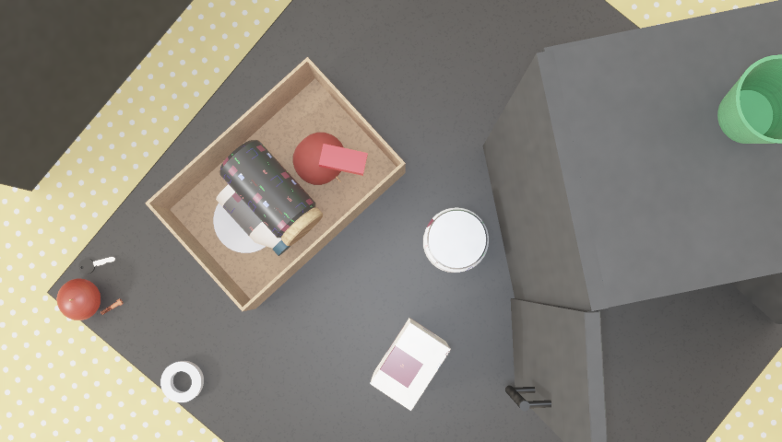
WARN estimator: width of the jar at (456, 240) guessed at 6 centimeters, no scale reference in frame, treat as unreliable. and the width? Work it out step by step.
Depth ≈ 134.5 cm
Edge pixels: (423, 240), (488, 240)
Size in the image = 488 - 423 = 65 px
Focal length ≈ 980 px
Physical size = depth · size in the image / focal length = 134.5 · 65 / 980 = 8.9 cm
